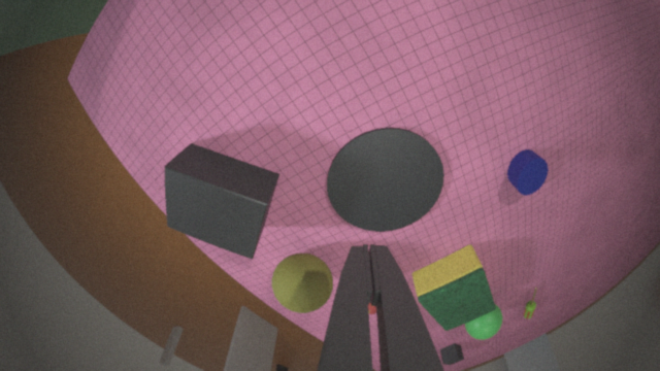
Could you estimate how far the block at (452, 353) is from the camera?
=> 36 cm
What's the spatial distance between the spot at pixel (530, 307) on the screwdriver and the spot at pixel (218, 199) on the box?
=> 47.9 cm
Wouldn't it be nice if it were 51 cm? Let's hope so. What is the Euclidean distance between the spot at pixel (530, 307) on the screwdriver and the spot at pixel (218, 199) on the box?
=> 47.9 cm
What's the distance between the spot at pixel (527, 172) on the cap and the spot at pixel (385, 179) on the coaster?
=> 12.2 cm
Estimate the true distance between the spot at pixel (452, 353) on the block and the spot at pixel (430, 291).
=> 29.6 cm
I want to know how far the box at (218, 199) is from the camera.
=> 15.4 cm
